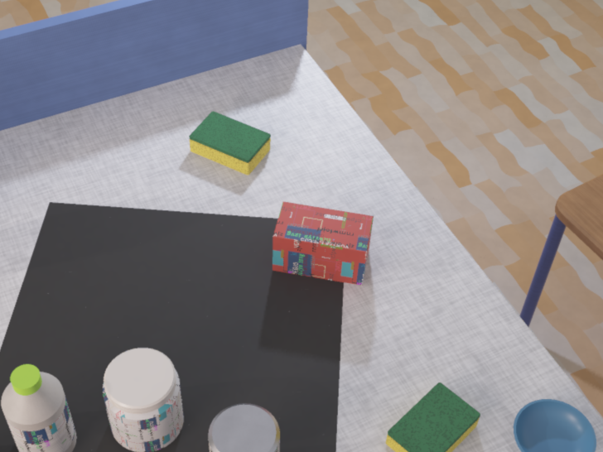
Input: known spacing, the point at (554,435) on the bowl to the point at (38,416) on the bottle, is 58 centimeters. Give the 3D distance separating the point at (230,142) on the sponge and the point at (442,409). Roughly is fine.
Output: ~51 centimeters
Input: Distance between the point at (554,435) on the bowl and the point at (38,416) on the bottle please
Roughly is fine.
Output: 58 centimeters
